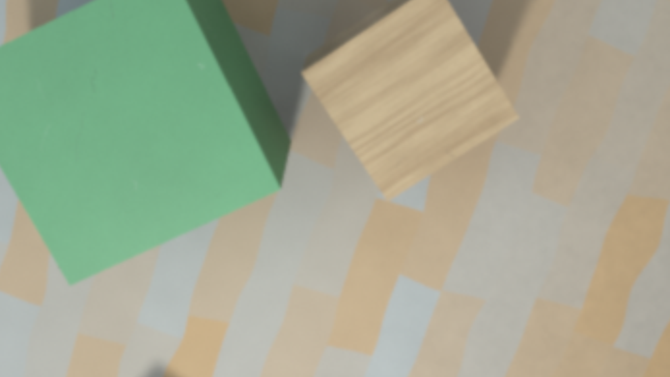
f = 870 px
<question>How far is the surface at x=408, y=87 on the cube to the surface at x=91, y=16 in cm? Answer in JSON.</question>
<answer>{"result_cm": 7.1}</answer>
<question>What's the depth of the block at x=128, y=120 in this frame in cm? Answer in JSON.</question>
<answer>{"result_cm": 18.5}</answer>
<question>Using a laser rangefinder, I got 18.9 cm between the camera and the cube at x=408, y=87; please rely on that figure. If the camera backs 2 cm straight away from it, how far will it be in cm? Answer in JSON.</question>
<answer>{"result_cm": 20.9}</answer>
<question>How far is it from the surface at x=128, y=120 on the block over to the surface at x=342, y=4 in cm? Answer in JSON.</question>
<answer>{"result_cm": 6.9}</answer>
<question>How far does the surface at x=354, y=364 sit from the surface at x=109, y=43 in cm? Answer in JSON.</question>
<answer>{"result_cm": 11.7}</answer>
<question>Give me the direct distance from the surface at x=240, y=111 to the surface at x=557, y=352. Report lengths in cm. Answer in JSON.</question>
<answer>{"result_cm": 12.3}</answer>
